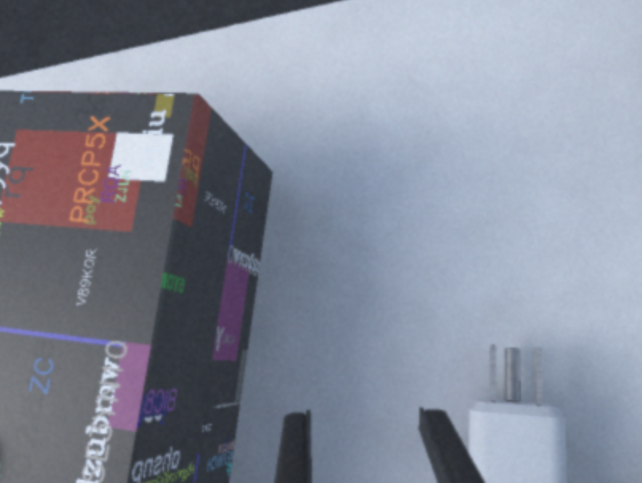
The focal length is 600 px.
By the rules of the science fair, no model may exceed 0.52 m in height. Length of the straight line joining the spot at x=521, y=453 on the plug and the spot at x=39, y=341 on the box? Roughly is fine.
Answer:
0.13 m
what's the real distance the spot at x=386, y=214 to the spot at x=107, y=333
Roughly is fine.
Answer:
0.1 m
